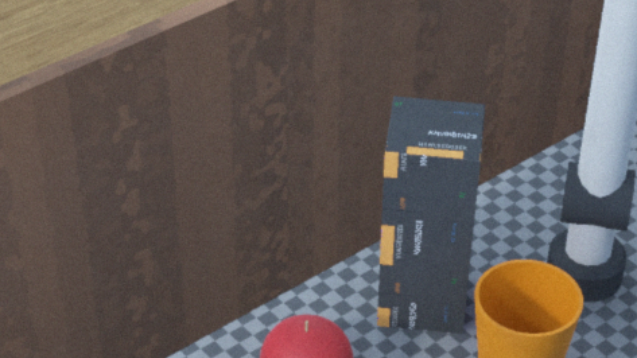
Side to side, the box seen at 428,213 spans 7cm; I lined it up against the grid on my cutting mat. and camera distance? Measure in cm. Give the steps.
True span ≈ 7.0 cm (as stated)
Edge pixels: (382, 210), (473, 219)
Span in pixels = √((473 − 382)² + (219 − 210)²) = 91 px
Focal length ≈ 1580 px
Depth = focal length × true span / span in pixels = 1580 × 7.0 / 91 = 121.5 cm
